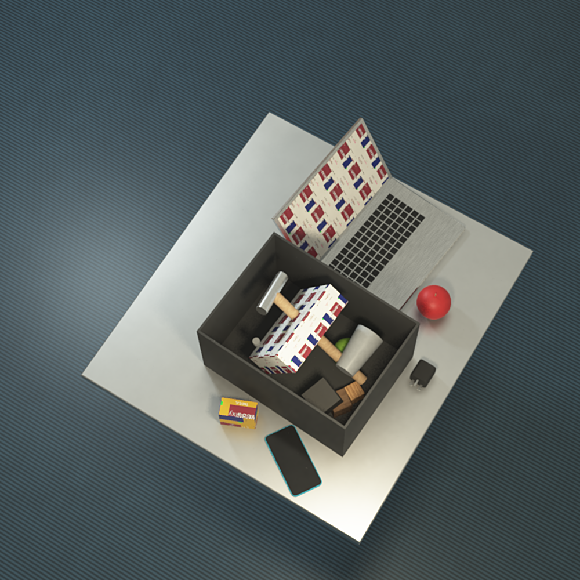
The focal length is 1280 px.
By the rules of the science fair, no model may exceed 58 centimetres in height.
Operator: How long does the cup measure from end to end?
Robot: 11 centimetres
